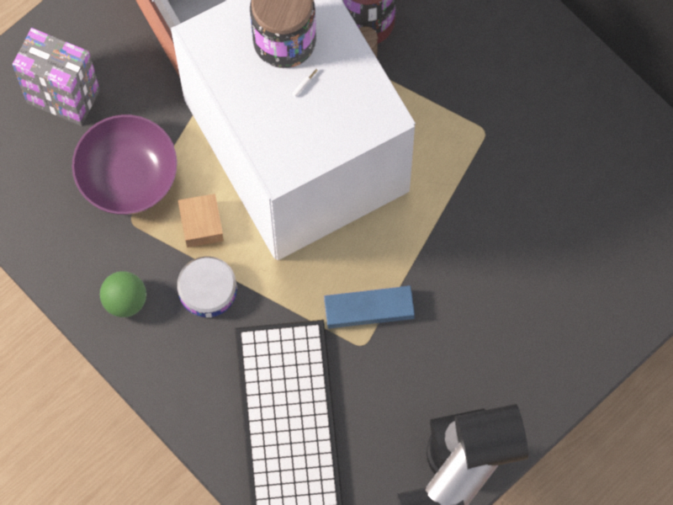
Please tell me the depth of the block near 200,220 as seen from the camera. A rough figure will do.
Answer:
Roughly 3.3 m.
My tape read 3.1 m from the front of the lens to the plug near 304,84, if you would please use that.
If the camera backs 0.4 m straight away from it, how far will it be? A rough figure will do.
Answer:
3.5 m.
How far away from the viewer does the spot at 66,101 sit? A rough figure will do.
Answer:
Roughly 3.3 m.
